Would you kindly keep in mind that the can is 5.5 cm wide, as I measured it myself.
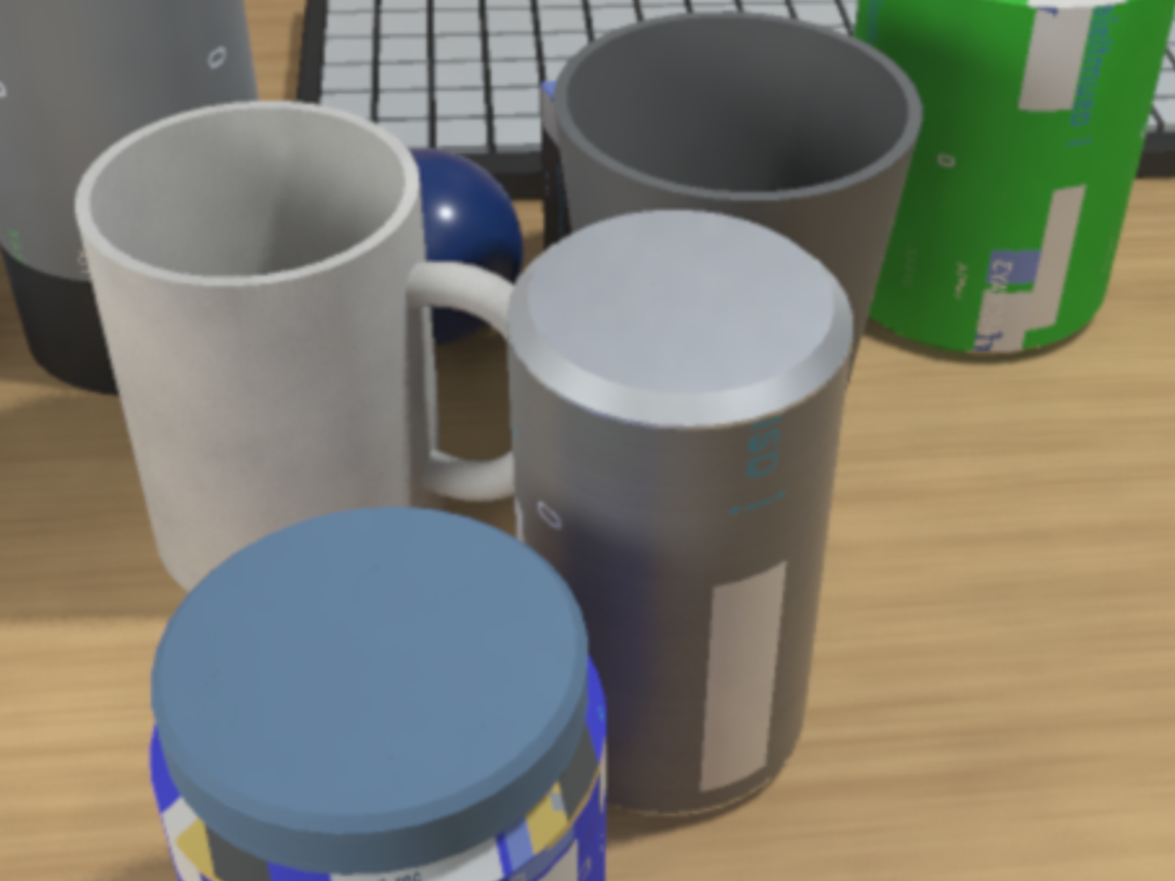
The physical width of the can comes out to 5.5 cm.
